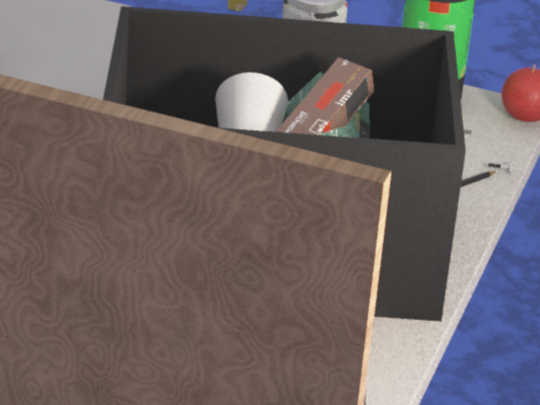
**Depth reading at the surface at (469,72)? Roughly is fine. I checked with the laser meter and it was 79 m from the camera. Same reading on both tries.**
I think there's been a mix-up: it looks like 4.4 m, not 79 m.

